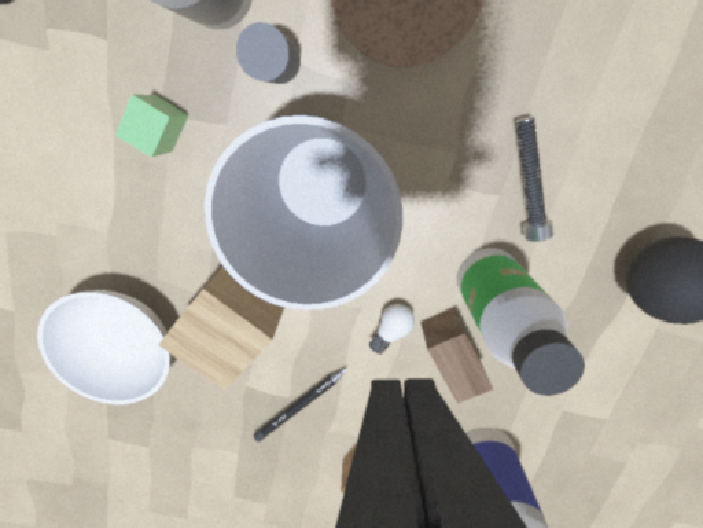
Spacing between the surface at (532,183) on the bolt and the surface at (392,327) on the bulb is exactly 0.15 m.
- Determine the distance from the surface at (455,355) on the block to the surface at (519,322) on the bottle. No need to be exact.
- Straight line: 0.09 m.
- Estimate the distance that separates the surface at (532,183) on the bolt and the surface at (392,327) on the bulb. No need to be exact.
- It comes to 0.15 m.
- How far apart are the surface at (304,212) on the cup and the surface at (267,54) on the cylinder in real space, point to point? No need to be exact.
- 0.12 m
